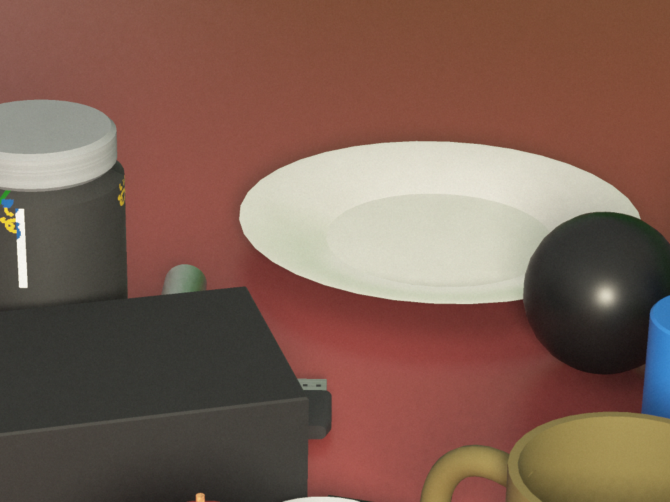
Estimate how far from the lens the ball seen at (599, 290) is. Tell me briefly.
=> The depth is 83.4 centimetres.
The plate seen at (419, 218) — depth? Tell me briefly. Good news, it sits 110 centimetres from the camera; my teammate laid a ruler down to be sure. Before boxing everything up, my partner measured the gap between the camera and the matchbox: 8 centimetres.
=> The camera is 110 centimetres from the plate seen at (419, 218).
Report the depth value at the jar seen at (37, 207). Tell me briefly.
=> 86.9 centimetres.
